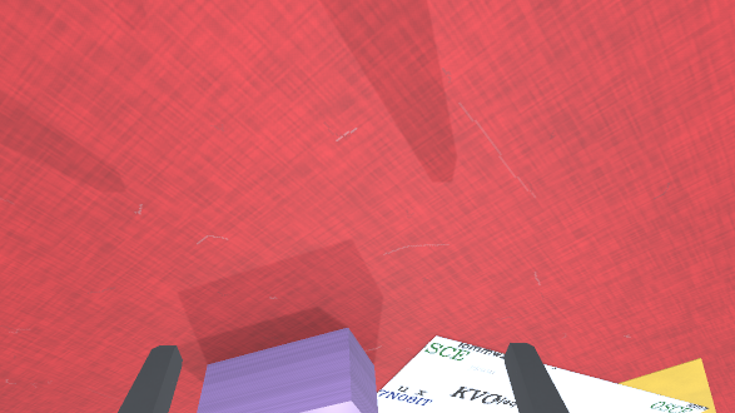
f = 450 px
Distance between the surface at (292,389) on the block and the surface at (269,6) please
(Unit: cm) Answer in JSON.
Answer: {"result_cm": 15.8}
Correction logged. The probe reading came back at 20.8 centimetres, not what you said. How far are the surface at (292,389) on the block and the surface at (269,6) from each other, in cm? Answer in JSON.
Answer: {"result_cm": 20.8}
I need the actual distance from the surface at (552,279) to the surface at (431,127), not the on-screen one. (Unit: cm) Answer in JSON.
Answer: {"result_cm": 13.2}
